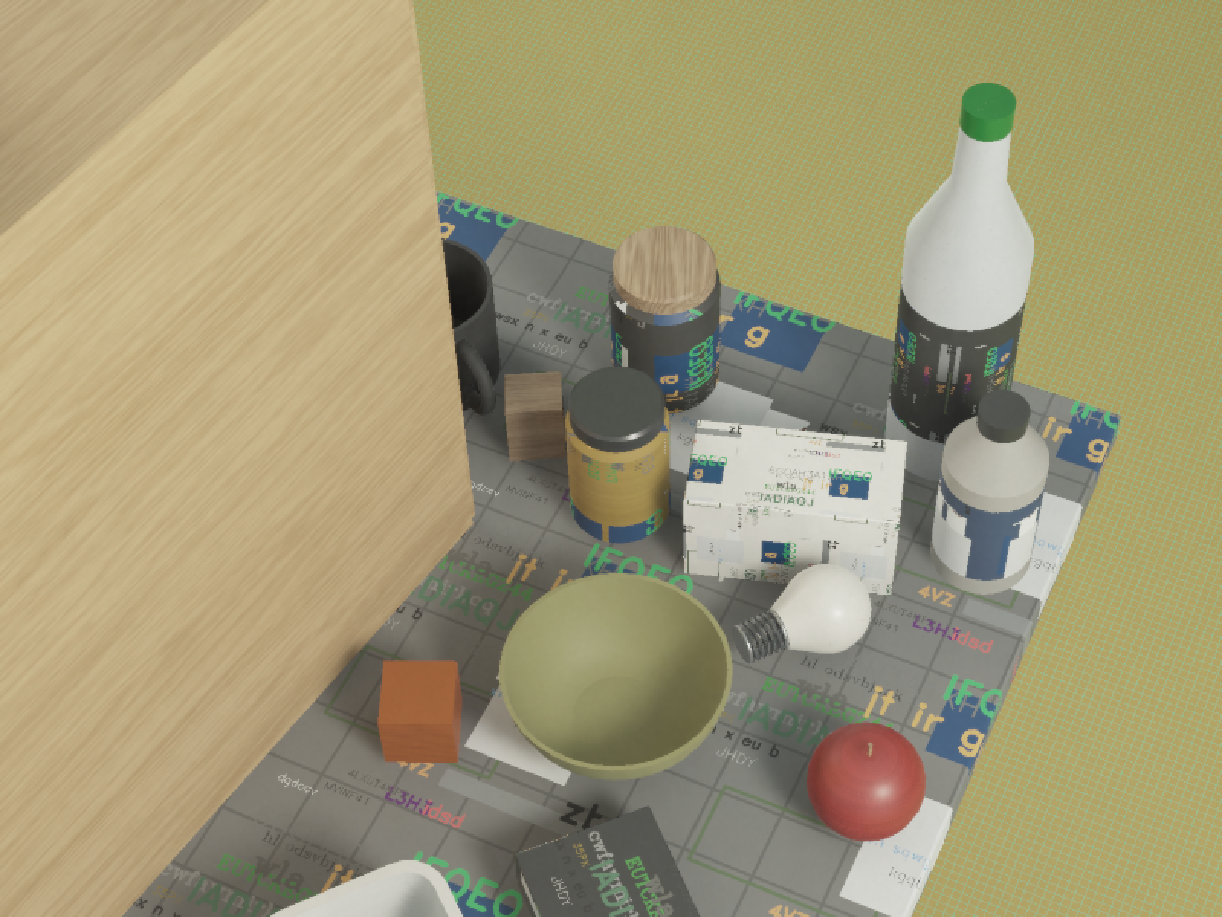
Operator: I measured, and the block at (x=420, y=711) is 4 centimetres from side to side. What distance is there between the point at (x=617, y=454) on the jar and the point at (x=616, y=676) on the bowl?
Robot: 11 centimetres.
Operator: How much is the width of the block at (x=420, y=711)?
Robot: 4 centimetres.
